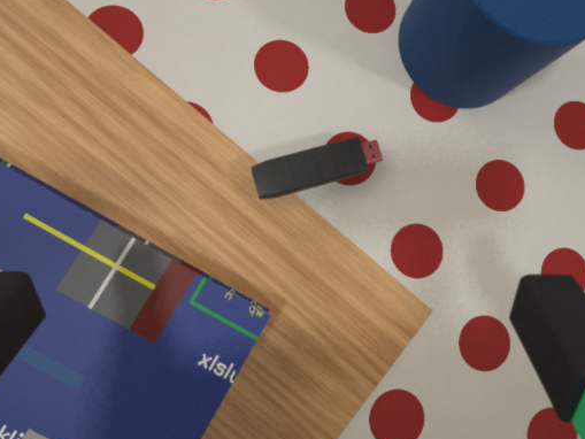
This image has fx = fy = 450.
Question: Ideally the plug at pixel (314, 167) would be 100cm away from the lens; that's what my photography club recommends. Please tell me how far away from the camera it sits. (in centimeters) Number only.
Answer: 15.9

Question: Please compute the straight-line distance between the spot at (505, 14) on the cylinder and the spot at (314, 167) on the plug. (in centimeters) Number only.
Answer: 7.5

